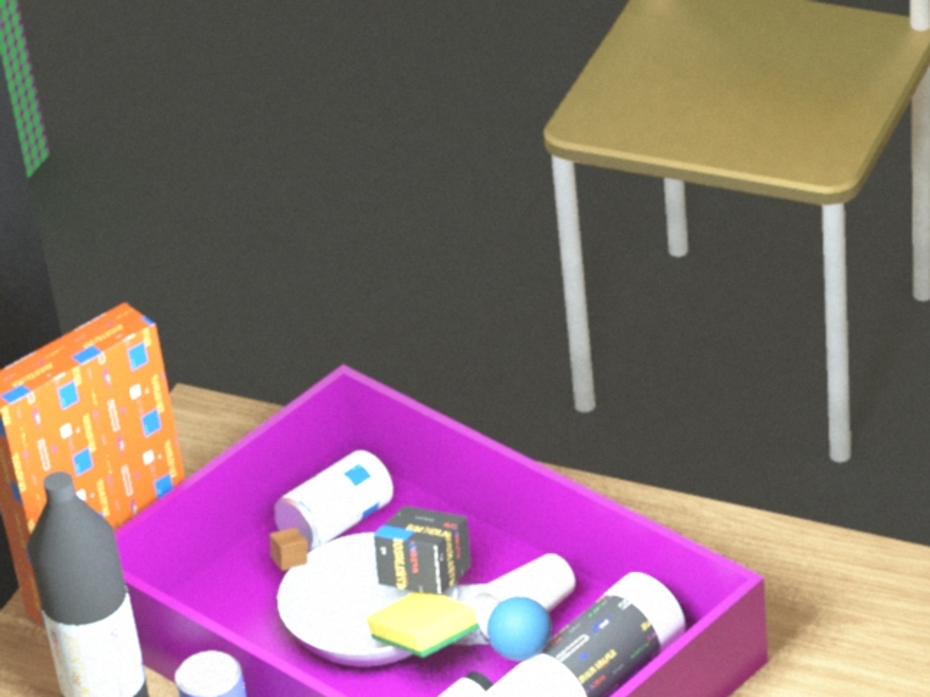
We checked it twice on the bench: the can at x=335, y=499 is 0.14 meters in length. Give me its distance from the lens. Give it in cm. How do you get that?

Actual size: about 14.0 cm (as stated)
Edge pixels: (290, 528), (385, 469)
Apparent size = sqrt((385 - 290)^2 + (528 - 469)^2) = 112 px
Focal length: about 3600 px
Depth = focal length * actual size / apparent size = 3600 * 14.0 / 112 = 450.0 cm
